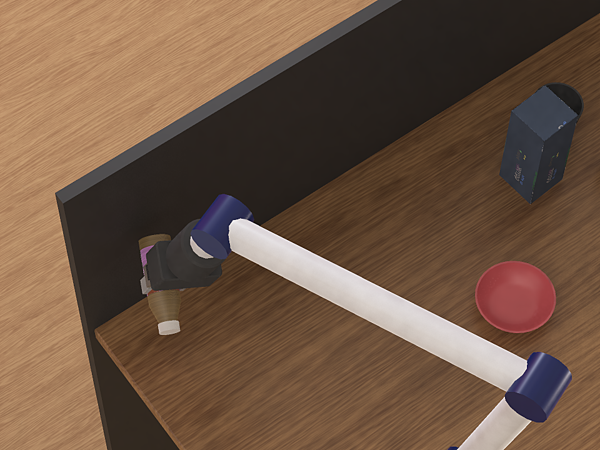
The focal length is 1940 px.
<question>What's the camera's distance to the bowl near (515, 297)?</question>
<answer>~9.7 feet.</answer>
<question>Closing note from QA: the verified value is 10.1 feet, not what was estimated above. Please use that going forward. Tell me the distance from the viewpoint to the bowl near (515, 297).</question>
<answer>10.1 feet.</answer>
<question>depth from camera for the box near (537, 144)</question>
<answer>~9.9 feet.</answer>
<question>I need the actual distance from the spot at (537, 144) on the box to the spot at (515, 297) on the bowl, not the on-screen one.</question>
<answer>~0.8 feet.</answer>
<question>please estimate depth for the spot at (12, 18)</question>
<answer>~14.4 feet.</answer>
